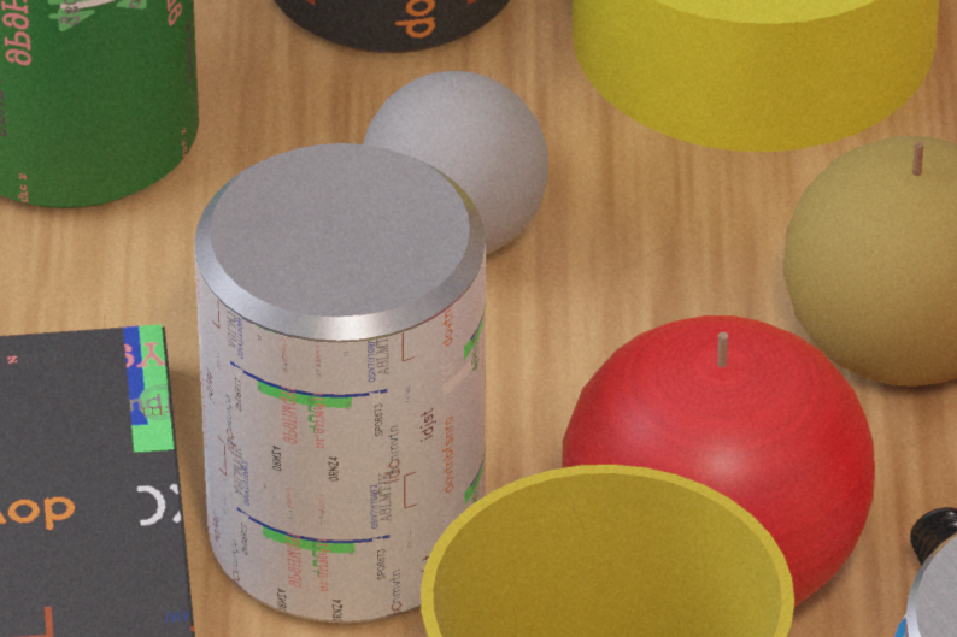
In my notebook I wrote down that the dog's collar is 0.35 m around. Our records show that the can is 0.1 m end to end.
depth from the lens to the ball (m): 1.22
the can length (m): 0.1
